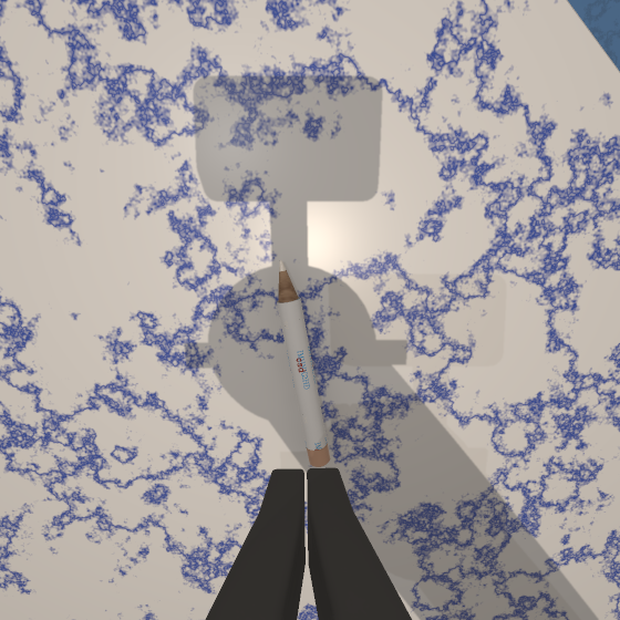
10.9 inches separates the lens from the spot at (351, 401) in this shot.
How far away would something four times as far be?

43.6 inches

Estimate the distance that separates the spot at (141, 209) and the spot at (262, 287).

~3.6 inches

